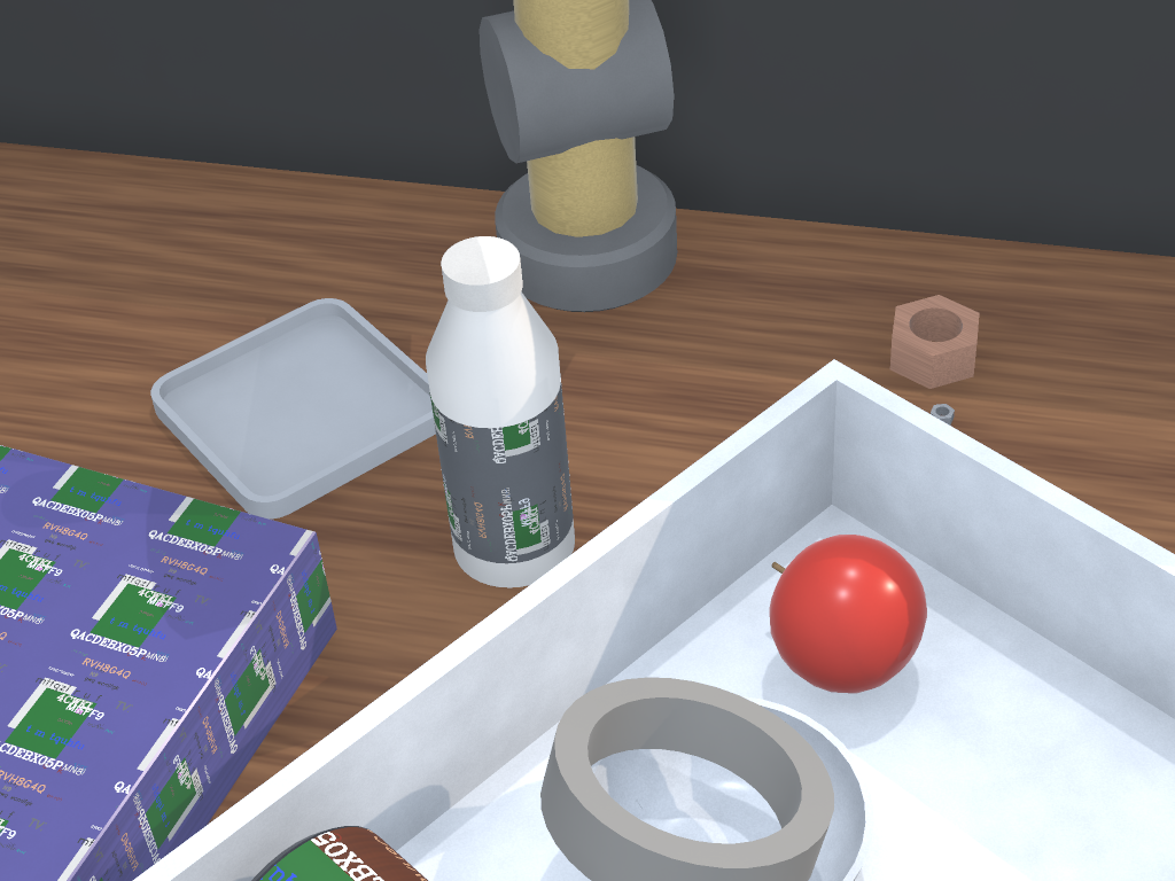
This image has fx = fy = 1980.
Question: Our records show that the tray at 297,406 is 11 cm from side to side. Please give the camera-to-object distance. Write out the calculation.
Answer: Real span ≈ 11.0 cm (your figure)
Edge pixels: (197, 459), (405, 354)
Span in the image = √((405 − 197)² + (459 − 354)²) = 233 px
Depth = focal length × real span ÷ span in the image = 1980 × 11.0 ÷ 233 = 93.5 cm
